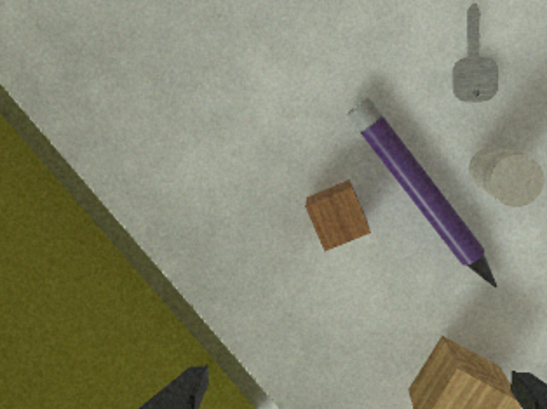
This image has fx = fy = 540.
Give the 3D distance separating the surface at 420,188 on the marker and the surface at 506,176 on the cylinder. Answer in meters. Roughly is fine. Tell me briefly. Somewhere around 0.05 meters.
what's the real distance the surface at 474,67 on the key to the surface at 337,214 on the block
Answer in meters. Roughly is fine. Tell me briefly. About 0.11 meters.
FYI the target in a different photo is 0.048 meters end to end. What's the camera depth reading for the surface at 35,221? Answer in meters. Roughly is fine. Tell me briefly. Maybe 0.92 meters.
